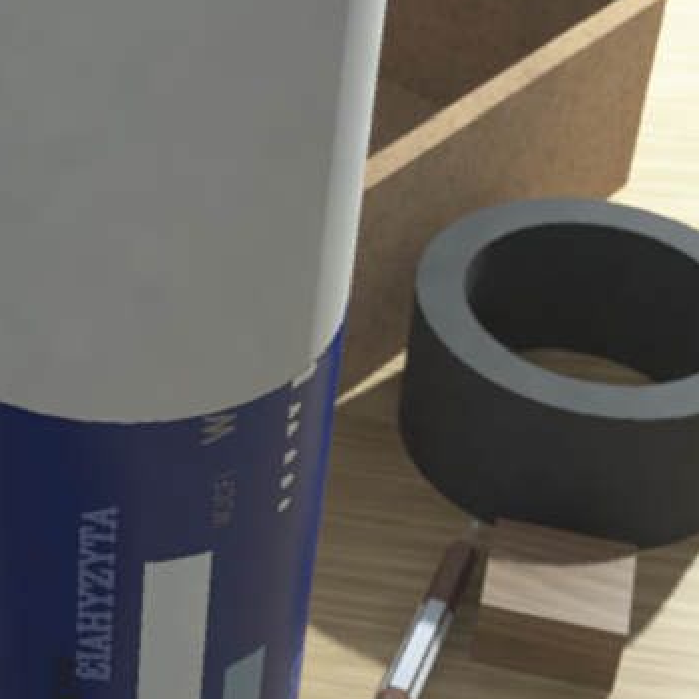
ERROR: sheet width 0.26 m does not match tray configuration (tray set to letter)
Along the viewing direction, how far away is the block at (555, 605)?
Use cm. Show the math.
True size ~ 3.6 cm
Endpoints: (482, 590), (628, 620)
Apparent size = sqrt((628 - 482)**2 + (620 - 590)**2) = 149 px
Focal length ~ 2050 px
Depth = focal length * true size / apparent size = 2050 * 3.6 / 149 = 49.5 cm
